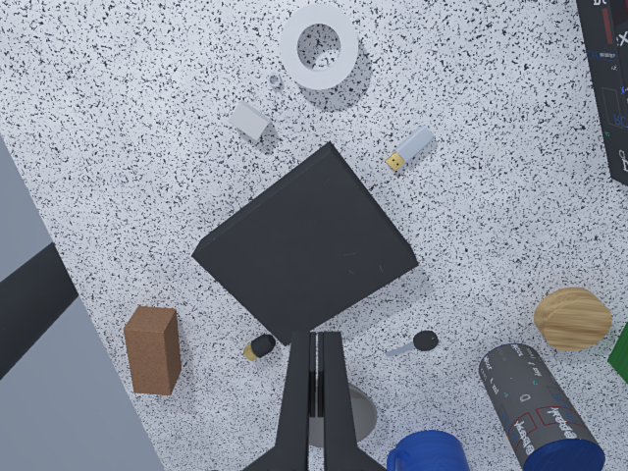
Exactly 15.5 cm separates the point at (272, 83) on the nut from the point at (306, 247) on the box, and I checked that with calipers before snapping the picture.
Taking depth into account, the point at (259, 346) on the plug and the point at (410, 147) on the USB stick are 28.2 cm apart.
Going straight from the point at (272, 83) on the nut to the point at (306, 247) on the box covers 15.5 cm.
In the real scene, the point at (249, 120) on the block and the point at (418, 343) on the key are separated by 32.7 cm, point to point.
